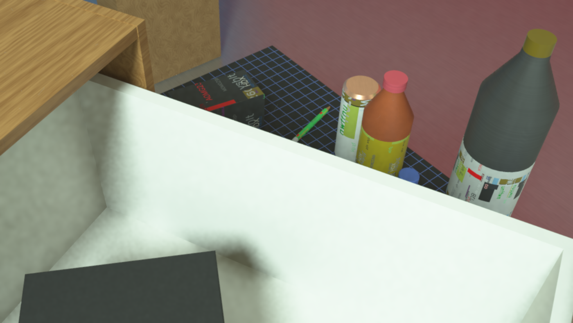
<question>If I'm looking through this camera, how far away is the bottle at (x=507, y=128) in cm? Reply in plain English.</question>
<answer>It's about 67.7 cm away.</answer>
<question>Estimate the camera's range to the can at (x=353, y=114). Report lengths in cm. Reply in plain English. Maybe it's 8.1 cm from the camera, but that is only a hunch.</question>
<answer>Close to 86.4 cm.</answer>
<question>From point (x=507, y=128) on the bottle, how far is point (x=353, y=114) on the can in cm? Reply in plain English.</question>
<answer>Just about 24.1 cm.</answer>
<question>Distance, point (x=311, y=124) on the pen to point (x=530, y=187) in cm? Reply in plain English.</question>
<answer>139.9 cm or so.</answer>
